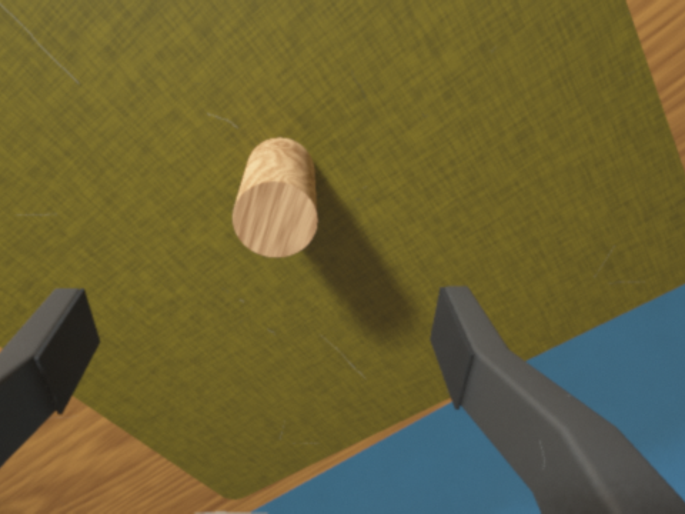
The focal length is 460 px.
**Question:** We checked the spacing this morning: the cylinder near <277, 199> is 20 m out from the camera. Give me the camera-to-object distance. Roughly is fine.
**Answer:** That 20 m doesn't fit this picture. I'd estimate 20 cm.

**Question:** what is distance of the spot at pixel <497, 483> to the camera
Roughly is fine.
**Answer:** 169 cm

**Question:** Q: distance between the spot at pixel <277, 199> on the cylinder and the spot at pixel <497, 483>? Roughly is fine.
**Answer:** 180 cm

